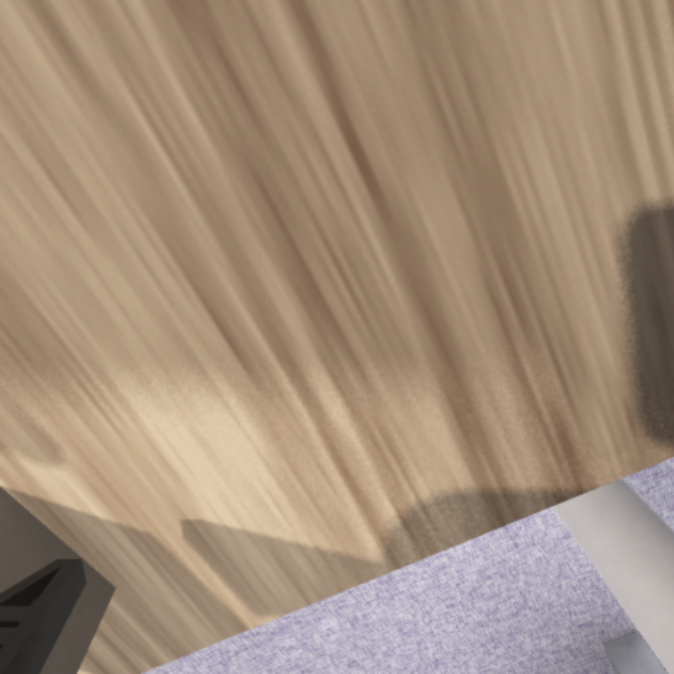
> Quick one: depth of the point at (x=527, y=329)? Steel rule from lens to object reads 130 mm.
130 mm
